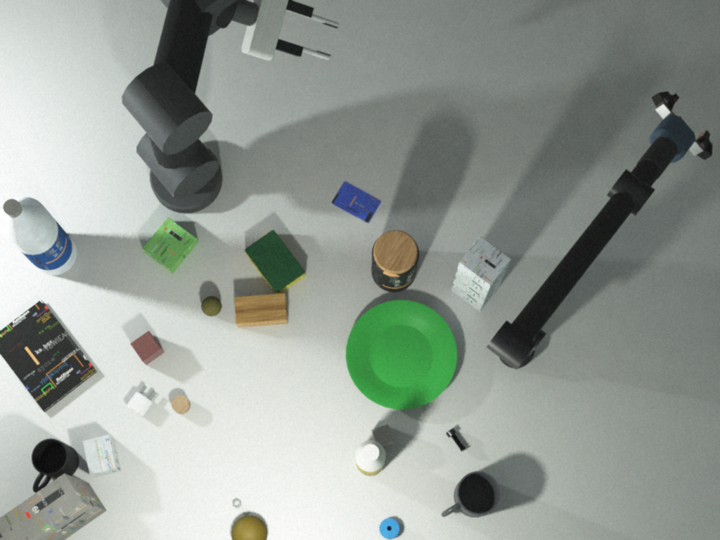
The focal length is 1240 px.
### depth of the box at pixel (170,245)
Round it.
approximately 2.4 meters

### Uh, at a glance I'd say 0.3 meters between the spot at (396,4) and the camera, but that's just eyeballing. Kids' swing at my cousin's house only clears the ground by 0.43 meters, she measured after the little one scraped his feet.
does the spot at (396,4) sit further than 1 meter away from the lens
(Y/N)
Y

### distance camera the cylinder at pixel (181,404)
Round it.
approximately 2.4 meters

